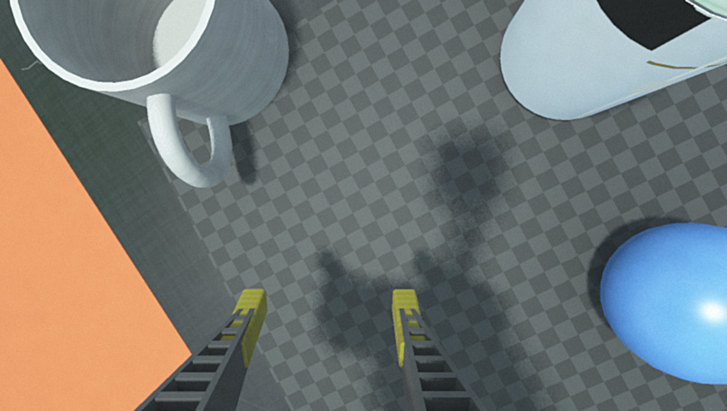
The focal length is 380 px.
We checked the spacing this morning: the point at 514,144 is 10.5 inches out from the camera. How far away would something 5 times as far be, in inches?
Going by the figure you gave, it's 52.5 inches.
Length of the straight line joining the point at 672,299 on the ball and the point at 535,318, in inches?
A straight line from the point at 672,299 on the ball to the point at 535,318 would be 3.7 inches long.
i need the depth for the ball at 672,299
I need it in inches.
The depth of the ball at 672,299 is 7.5 inches.
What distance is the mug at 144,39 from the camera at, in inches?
The distance from the camera to the mug at 144,39 is 10.9 inches.
